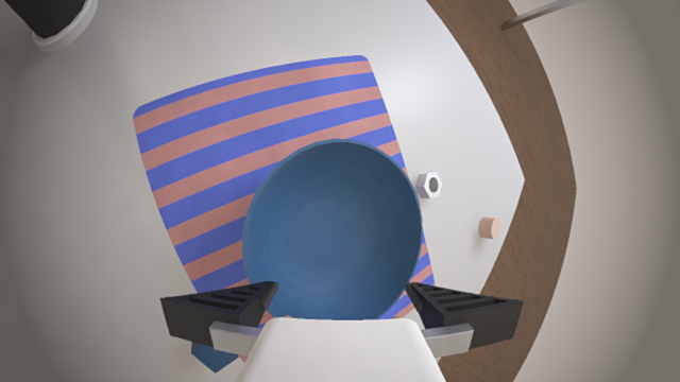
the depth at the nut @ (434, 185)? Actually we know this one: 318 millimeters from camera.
318 millimeters
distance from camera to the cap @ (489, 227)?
About 369 millimeters
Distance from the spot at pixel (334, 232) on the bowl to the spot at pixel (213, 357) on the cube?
About 174 millimeters
